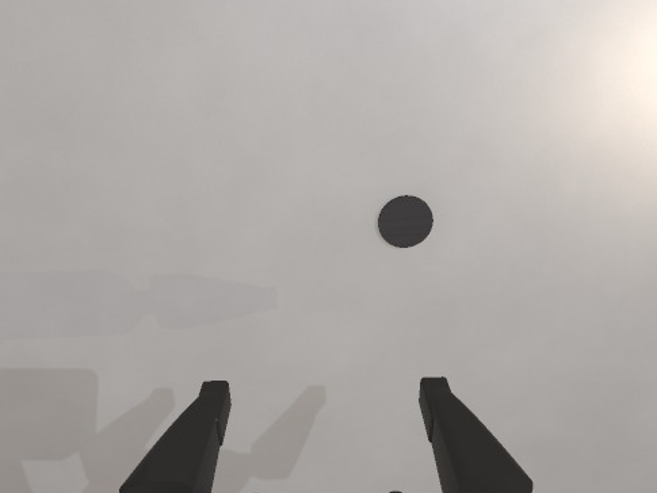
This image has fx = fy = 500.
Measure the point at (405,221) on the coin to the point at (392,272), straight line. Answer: 2.6 cm
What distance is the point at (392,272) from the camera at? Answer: 23.2 cm
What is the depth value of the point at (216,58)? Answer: 19.2 cm
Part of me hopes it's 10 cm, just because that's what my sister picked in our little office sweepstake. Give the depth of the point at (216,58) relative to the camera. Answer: 19.2 cm
